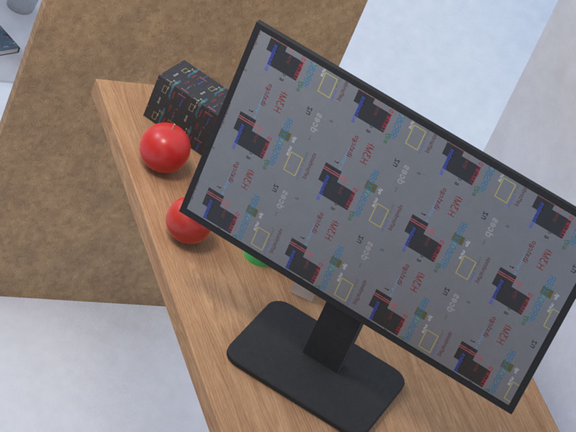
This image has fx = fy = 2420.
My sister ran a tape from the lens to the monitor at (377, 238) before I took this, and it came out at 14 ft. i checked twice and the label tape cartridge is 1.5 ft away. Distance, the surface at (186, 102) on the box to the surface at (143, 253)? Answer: 3.4 ft.
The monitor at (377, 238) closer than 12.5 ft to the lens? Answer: No.
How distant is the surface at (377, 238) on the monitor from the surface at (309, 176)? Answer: 0.5 ft.
